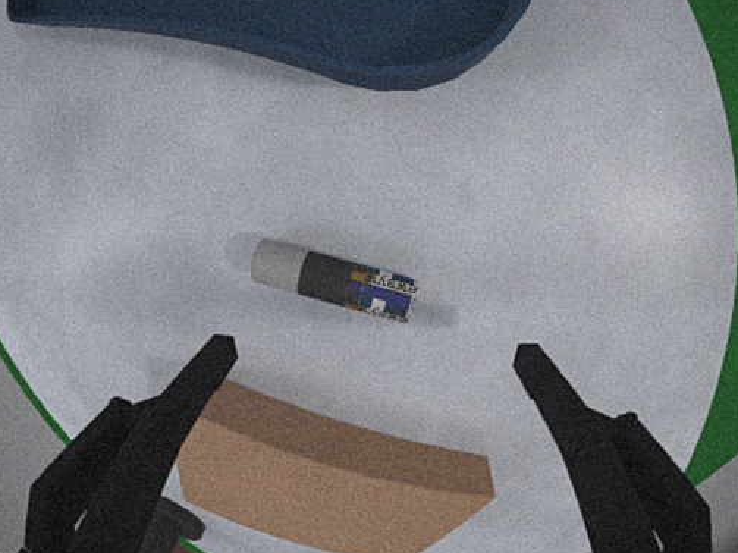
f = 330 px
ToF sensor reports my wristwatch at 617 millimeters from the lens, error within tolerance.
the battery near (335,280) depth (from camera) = 121 millimeters
